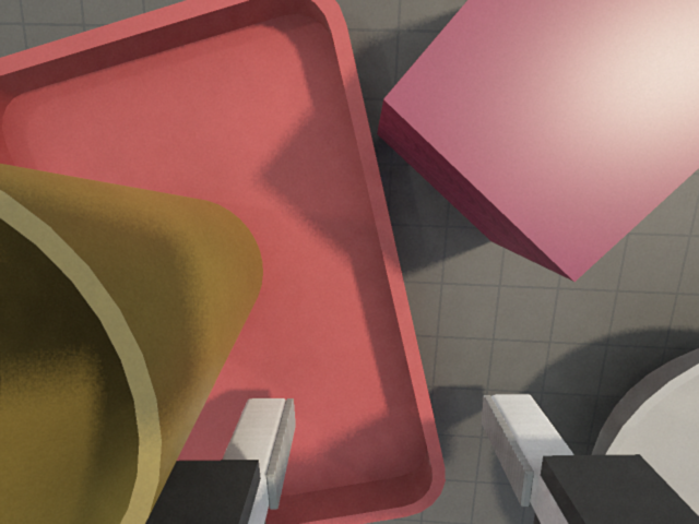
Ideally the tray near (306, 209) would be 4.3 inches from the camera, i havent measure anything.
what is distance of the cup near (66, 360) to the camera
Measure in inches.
4.1 inches.

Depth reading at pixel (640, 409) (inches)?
4.4 inches.

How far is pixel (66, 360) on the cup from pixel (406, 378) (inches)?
4.2 inches.

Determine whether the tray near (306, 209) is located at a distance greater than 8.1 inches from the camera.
No.

